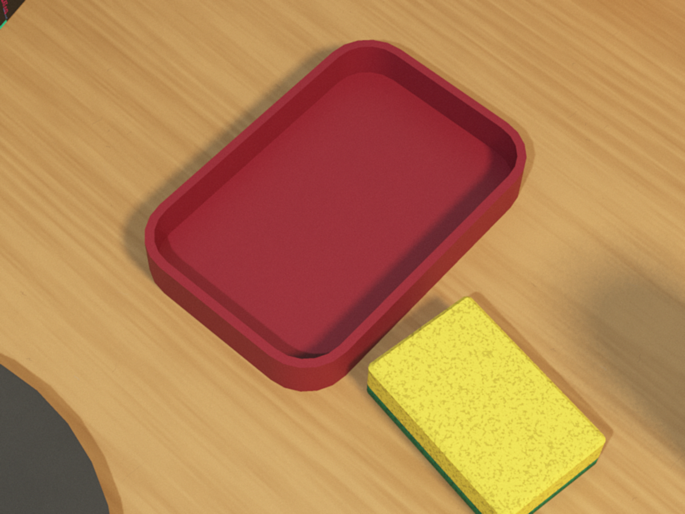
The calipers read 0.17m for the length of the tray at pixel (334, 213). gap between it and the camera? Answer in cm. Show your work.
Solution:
Actual size ≈ 17.0 cm (from the question)
Edge pixels: (212, 331), (453, 85)
Size in the image = √((453 − 212)² + (331 − 85)²) = 344 px
Focal length ≈ 1490 px
Depth = focal length × actual size ÷ size in the image = 1490 × 17.0 ÷ 344 = 73.6 cm
